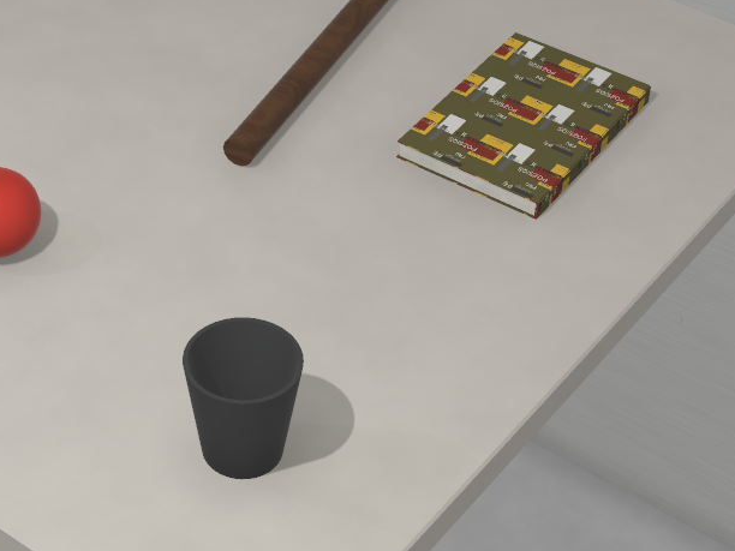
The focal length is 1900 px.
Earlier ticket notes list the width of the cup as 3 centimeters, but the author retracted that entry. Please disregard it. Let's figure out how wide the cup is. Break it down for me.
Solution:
Depth ≈ 115.5 cm
Edges: (192, 409), (298, 385)
Size in the image = √((298 - 192)² + (409 - 385)²) = 109 px
Physical size = depth × size in the image / focal length = 115.5 × 109 / 1900 = 6.6 cm
